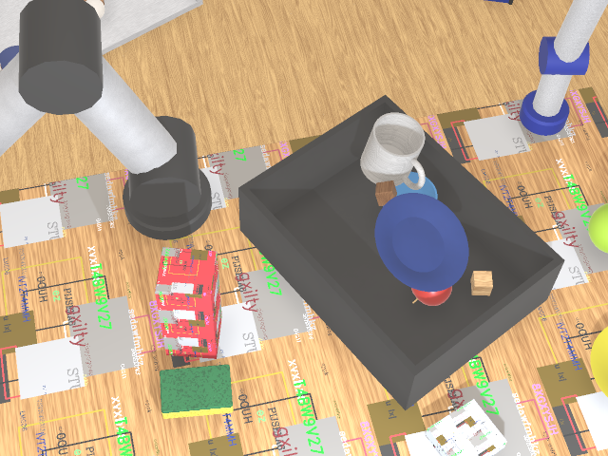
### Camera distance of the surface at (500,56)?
2.82 m.

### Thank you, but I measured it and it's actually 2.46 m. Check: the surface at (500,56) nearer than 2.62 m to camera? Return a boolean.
True

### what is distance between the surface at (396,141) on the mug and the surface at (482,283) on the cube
0.23 m.

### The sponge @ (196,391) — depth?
1.35 m.

